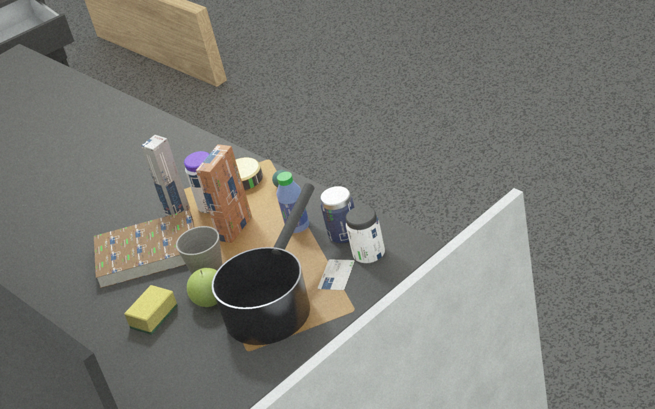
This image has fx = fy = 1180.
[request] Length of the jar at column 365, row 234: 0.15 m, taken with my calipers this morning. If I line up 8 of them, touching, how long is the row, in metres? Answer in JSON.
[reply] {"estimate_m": 1.2}
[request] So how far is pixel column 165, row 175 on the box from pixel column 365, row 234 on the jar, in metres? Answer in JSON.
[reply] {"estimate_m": 0.65}
